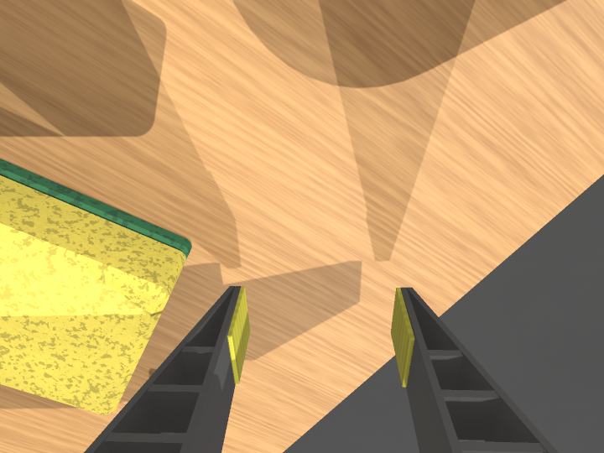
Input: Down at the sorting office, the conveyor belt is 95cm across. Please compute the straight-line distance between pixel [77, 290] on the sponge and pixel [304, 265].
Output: 6.4cm
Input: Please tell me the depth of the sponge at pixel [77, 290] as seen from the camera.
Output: 9.7cm
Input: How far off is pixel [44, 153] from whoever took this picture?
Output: 10.7cm
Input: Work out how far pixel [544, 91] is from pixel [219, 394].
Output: 10.9cm
